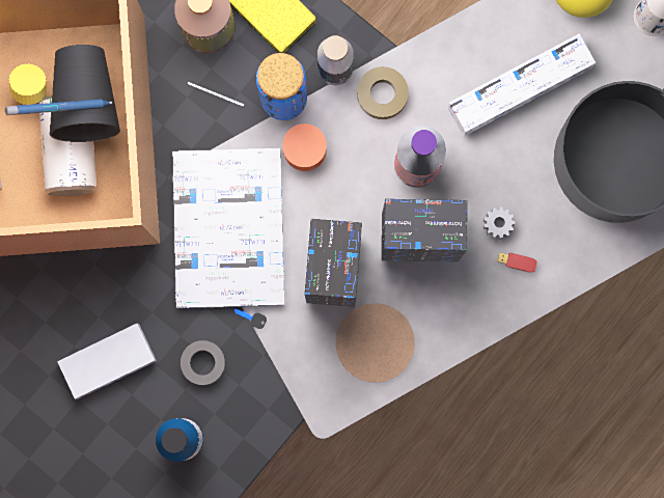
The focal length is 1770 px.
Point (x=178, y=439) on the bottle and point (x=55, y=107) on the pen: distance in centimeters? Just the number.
43
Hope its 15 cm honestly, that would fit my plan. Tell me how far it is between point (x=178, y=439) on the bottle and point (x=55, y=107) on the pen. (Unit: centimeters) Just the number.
43
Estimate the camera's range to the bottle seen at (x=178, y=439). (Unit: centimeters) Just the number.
213
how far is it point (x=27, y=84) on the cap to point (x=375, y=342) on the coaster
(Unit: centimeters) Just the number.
55
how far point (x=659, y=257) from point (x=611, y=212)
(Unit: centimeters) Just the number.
75
